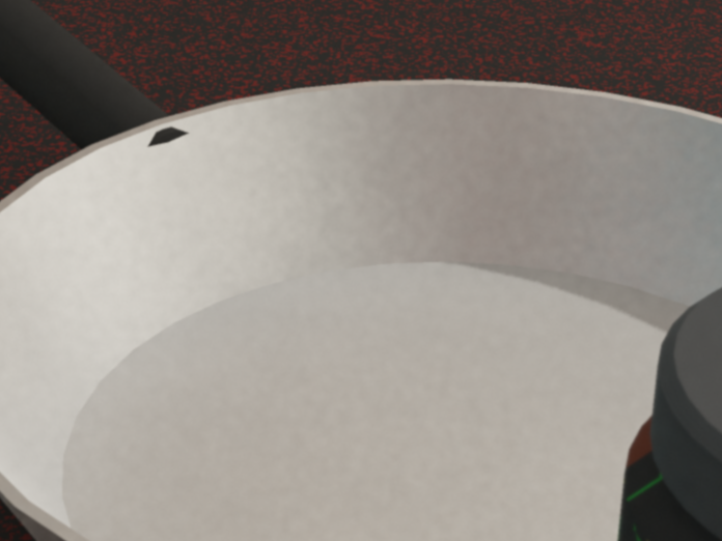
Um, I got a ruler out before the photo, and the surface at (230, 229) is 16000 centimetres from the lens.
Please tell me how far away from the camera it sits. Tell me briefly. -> That 16000 centimetres doesn't fit this picture. I'd estimate 54.1 centimetres.
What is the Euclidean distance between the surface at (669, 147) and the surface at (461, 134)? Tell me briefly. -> Just about 5.5 centimetres.
